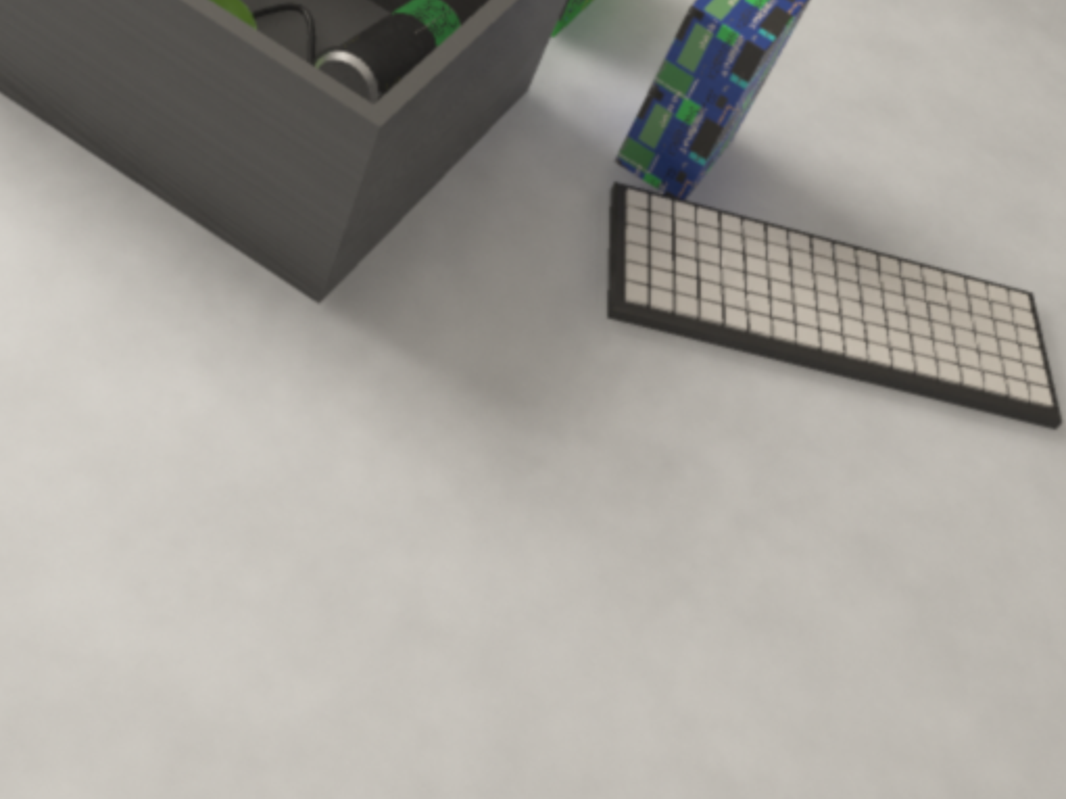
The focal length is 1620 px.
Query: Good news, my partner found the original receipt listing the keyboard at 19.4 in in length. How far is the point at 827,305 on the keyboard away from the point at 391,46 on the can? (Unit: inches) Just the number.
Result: 20.6
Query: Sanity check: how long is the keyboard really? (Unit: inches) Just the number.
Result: 19.4
